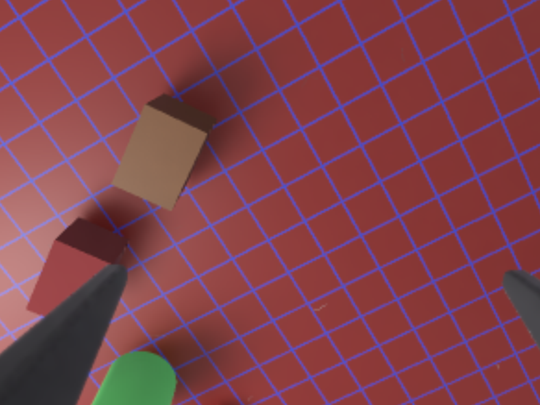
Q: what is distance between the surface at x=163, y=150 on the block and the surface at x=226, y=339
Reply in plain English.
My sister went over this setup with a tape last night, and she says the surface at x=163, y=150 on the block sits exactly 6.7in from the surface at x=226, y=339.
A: Between the surface at x=163, y=150 on the block and the surface at x=226, y=339, the distance is 6.7in.
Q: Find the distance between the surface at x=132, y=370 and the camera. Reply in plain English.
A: Relative to the camera, the surface at x=132, y=370 sits at a depth of 13.7in.
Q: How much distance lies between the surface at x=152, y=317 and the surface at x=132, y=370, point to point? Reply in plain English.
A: Taking depth into account, the surface at x=152, y=317 and the surface at x=132, y=370 are 1.5in apart.
